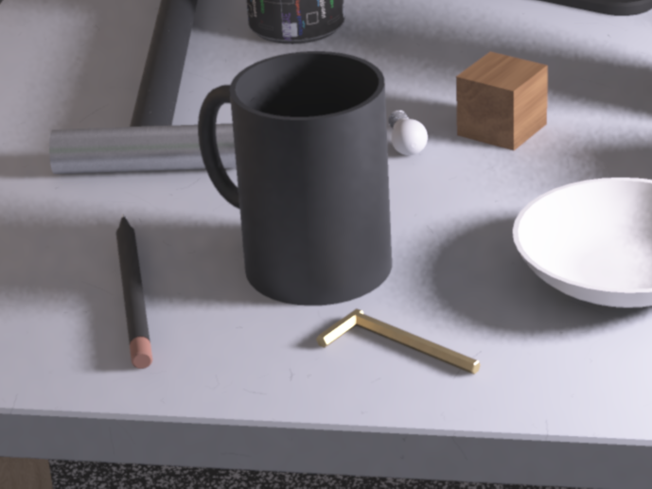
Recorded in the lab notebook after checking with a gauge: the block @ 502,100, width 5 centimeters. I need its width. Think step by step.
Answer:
True size = 5.0 cm, as given
There's nothing to calculate: the width is 5.0 cm.
